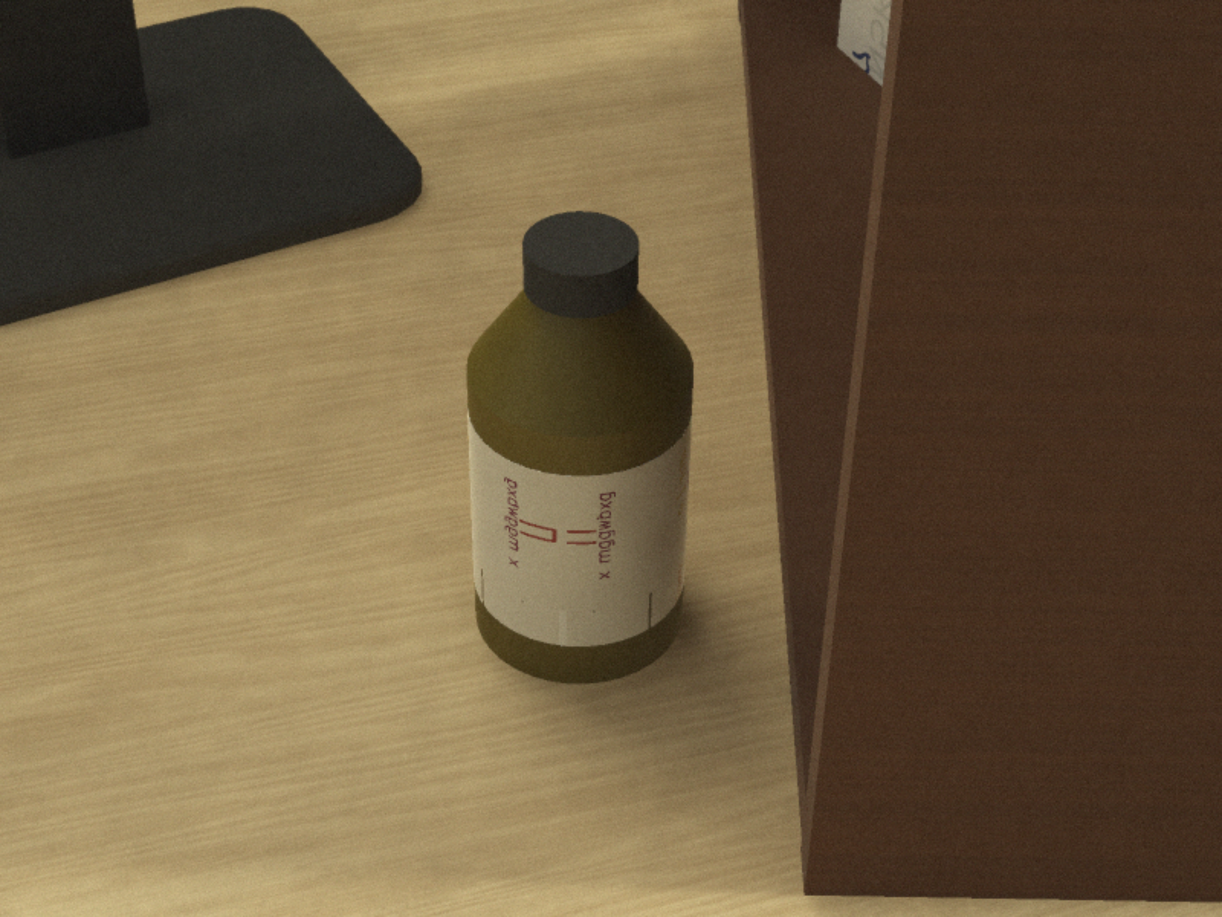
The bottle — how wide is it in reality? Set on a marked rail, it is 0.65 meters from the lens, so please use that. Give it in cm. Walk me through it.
Depth = 65.0 cm (given)
Endpoints: (469, 447), (689, 447)
Span in pixels = 689 - 469 = 220 px
Focal length: about 2110 px
Real span = depth * span in pixels / focal length = 65.0 * 220 / 2110 = 6.8 cm
